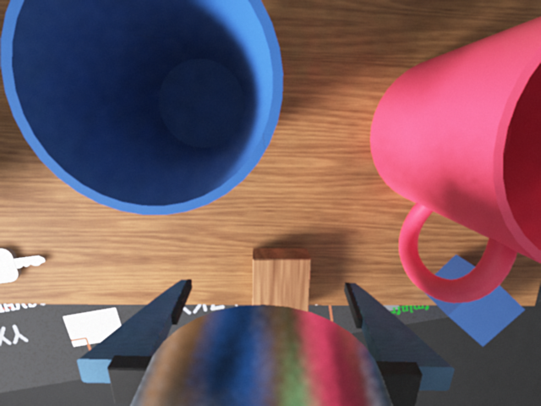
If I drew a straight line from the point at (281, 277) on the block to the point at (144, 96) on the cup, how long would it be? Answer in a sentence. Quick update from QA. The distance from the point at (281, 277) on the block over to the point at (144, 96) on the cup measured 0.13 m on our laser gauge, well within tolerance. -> The stated value is 0.13 m.
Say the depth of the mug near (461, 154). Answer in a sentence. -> It's 0.112 m away.
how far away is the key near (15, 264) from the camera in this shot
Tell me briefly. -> 0.208 m.
